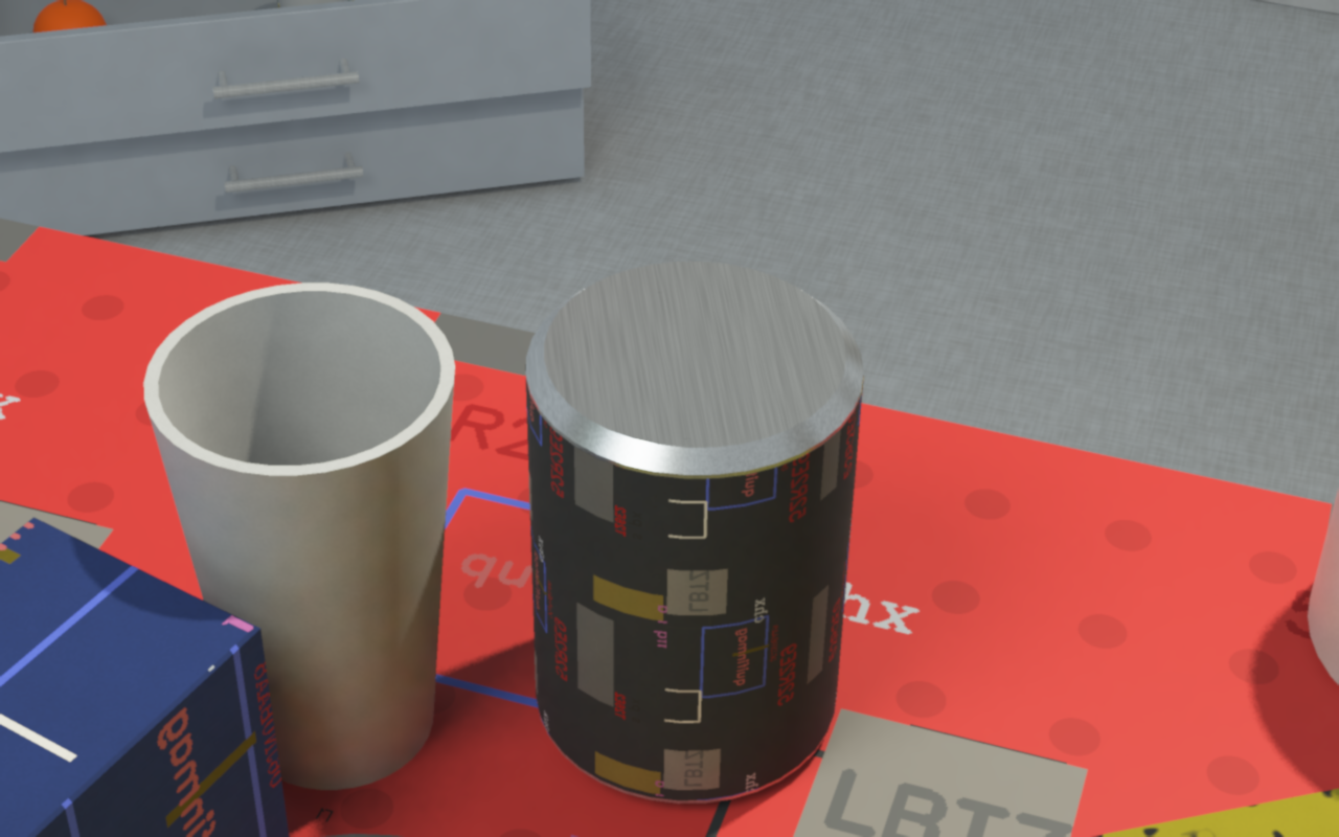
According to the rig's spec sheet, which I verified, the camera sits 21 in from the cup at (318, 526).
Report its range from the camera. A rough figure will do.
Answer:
No need to estimate: it's 21 in.
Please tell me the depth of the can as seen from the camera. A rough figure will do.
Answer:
That's 21 in.
